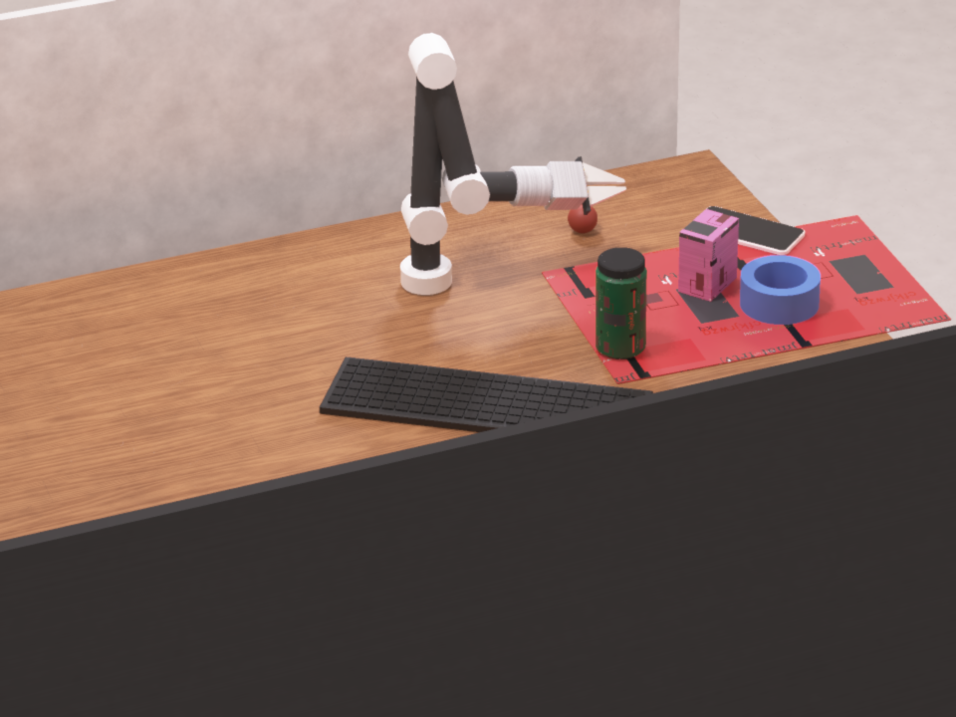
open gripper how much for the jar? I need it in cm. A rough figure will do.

Roughly 7 cm.

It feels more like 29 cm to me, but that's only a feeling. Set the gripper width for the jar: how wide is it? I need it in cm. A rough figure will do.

Roughly 7 cm.

